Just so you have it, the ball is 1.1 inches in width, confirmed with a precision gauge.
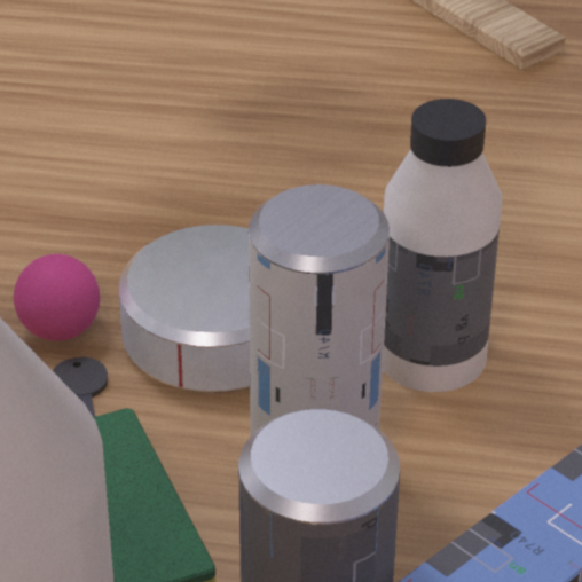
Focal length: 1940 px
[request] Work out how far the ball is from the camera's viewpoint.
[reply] That's 25 inches.
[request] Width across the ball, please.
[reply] Using the given value, 1.1 inches.
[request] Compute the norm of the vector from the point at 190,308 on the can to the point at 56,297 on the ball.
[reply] I get 1.8 inches.
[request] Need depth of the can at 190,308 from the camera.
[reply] The camera is 24.5 inches from the can at 190,308.
